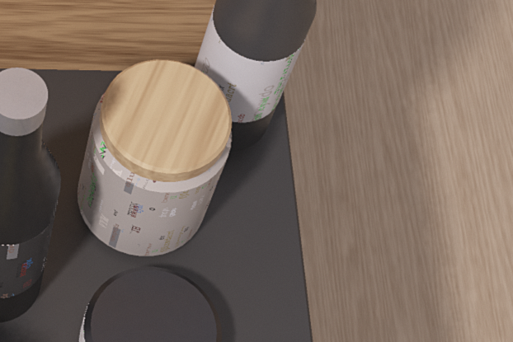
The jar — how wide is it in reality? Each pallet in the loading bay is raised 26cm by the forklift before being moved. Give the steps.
Depth ~ 89.5 cm
Edges: (88, 137), (219, 177)
Apparent span = sqrt((219 - 88)**2 + (177 - 137)**2) = 137 px
Focal length ~ 1500 px
Real span = depth * apparent span / focal length = 89.5 * 137 / 1500 = 8.2 cm
